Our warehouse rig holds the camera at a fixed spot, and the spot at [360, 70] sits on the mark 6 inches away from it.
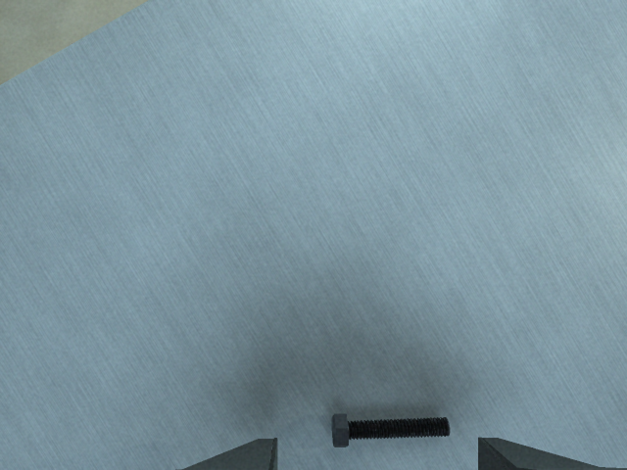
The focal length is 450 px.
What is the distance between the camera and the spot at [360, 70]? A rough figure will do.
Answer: 6 inches.
